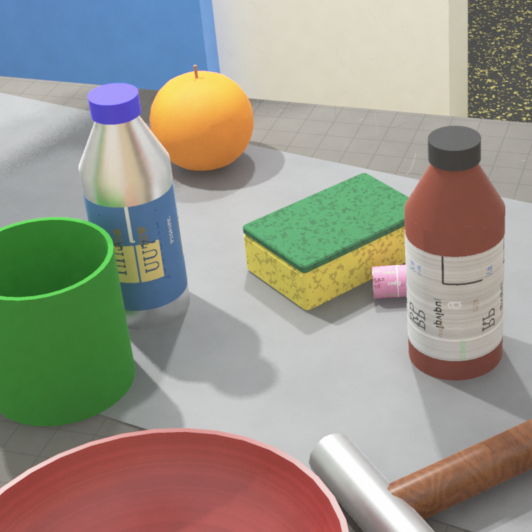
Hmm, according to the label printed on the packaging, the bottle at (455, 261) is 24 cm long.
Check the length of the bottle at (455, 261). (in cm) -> 24
